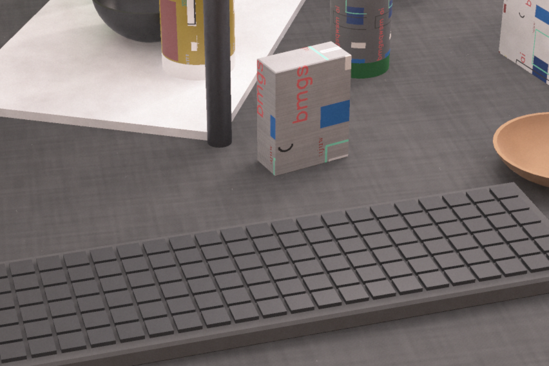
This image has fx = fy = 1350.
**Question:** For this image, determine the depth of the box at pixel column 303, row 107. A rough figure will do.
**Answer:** 105 centimeters

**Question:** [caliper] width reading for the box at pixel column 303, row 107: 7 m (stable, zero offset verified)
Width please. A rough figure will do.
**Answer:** That 7 m doesn't fit this picture. I'd estimate 7 centimeters.

